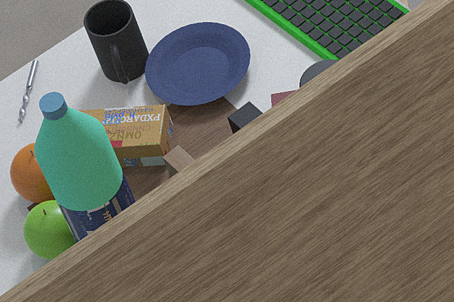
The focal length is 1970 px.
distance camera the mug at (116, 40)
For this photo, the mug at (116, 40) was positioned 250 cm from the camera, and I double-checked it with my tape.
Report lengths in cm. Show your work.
Depth = 250.0 cm (given)
No estimate is needed, so the answer is 250.0 cm.
